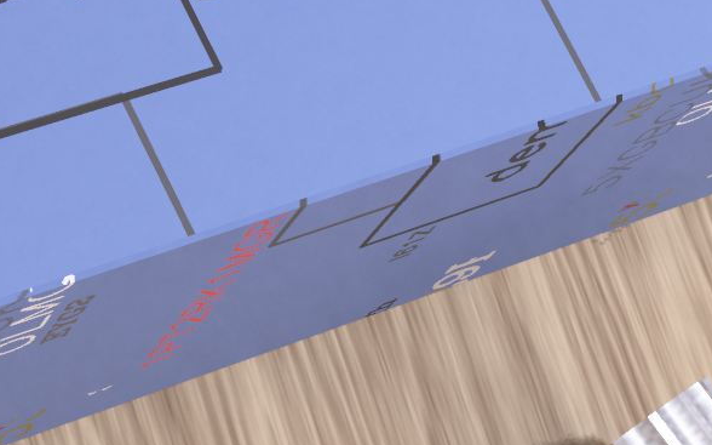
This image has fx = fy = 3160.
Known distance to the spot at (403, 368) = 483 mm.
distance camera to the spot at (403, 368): 483 mm
